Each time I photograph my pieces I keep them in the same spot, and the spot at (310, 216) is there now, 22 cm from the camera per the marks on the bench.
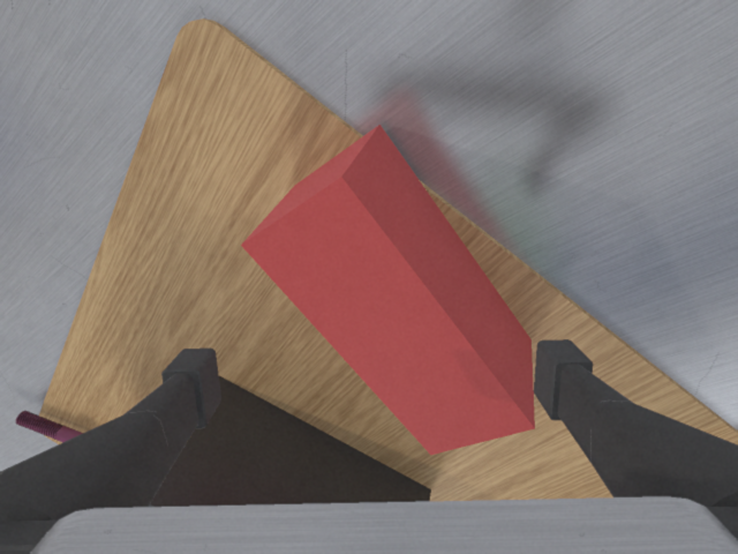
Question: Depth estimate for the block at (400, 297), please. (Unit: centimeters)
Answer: 23.3 cm

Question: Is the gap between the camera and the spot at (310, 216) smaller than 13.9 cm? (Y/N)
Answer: N

